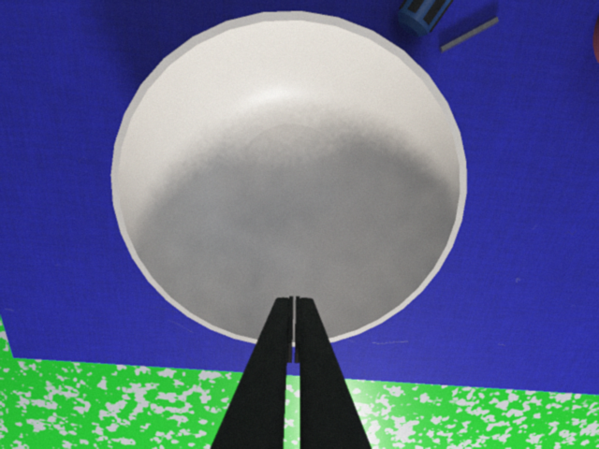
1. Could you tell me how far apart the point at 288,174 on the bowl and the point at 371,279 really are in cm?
about 7.9 centimetres
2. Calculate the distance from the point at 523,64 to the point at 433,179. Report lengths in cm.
about 8.6 centimetres
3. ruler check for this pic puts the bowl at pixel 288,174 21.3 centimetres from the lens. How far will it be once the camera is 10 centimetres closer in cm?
11.3 centimetres
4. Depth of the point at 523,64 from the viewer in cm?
about 19.4 centimetres
